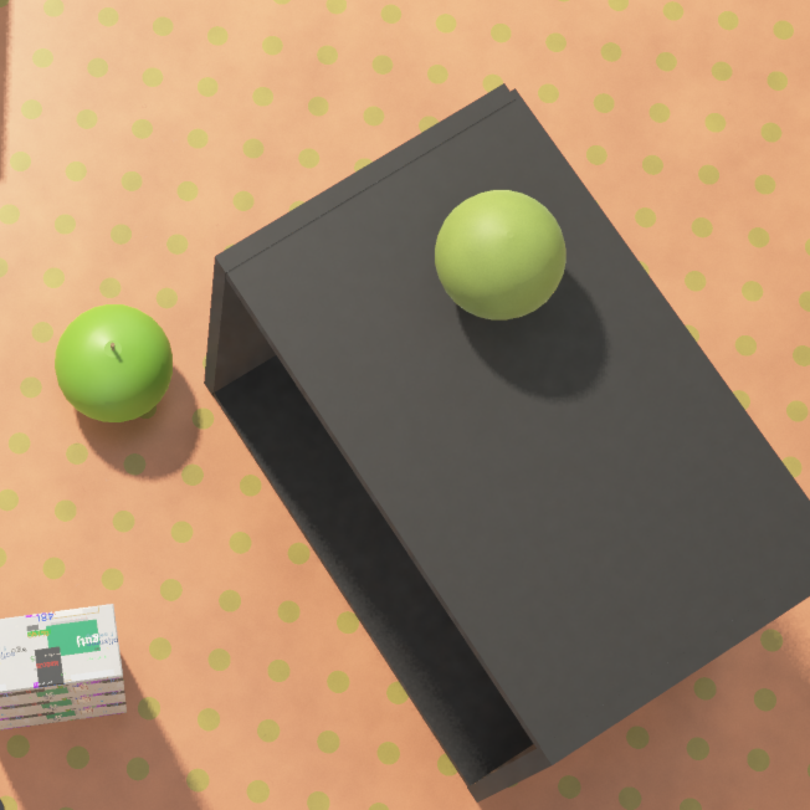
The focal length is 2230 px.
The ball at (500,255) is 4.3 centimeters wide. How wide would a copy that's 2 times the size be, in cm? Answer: 8.6 centimeters.
